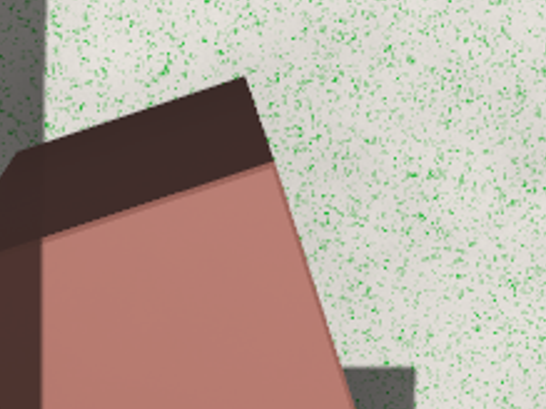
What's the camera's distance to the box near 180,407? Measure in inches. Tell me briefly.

Depth: 7.8 in.

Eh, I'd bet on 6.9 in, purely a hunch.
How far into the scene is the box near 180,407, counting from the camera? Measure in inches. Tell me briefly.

About 7.8 in.

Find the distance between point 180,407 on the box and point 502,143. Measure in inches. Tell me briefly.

Approximately 5.1 in.

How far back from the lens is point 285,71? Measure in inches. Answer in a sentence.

It's 11.3 in away.

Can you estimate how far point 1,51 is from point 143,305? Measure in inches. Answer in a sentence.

My estimate is 4.3 in.

